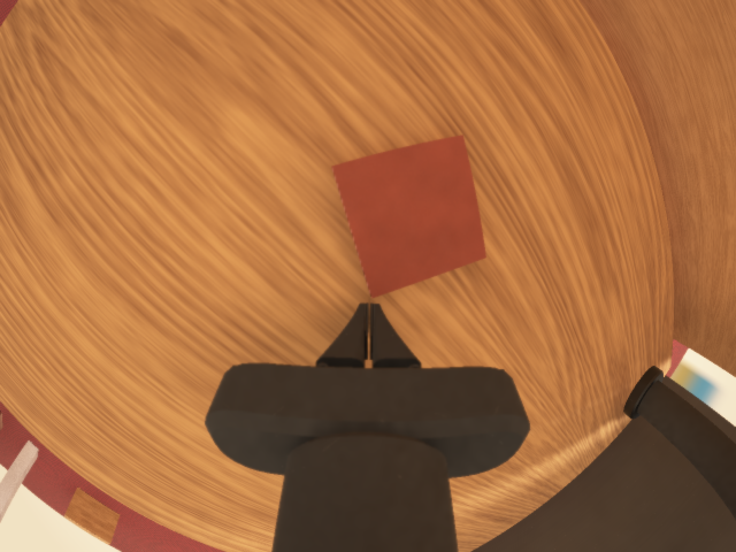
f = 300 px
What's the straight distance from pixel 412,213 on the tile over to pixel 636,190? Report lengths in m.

Roughly 0.227 m.

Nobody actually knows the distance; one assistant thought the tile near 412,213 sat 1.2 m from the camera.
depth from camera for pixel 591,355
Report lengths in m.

The depth is 0.233 m.

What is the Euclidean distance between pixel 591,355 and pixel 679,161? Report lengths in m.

The distance is about 0.248 m.

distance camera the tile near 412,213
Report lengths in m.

Close to 0.148 m.

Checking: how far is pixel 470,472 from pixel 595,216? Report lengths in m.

Looks like 0.201 m.

